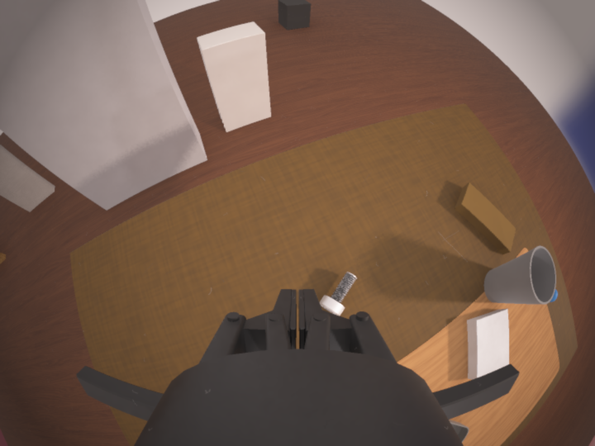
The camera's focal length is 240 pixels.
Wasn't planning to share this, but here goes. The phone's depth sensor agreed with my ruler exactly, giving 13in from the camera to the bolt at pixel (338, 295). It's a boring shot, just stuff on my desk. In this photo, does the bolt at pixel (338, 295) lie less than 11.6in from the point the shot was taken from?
No
